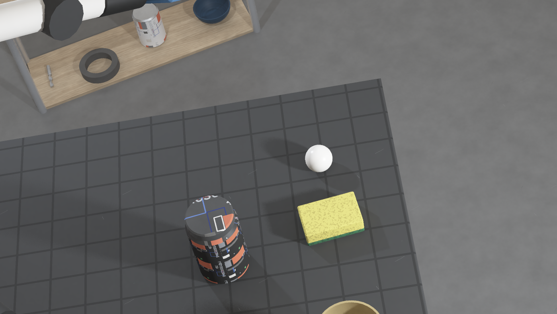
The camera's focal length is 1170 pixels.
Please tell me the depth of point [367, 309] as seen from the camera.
1.55 meters

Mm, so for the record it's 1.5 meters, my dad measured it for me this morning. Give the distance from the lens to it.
1.5 meters

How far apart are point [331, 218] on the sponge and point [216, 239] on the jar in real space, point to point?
0.18 meters

